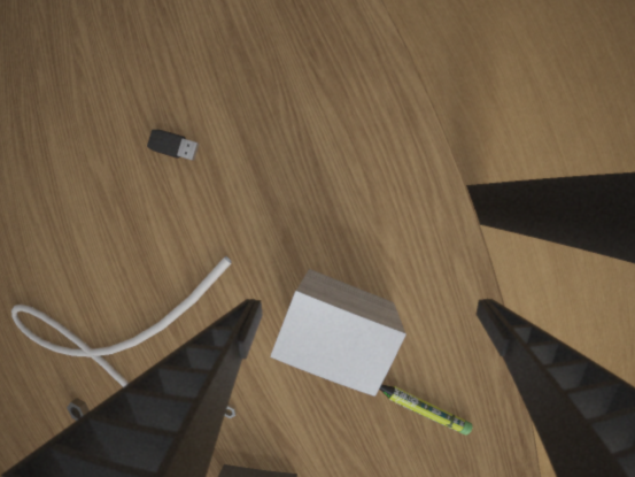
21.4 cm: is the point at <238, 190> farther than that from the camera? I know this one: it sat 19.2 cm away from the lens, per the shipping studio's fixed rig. no
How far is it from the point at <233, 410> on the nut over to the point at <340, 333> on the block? roughly 10.4 cm
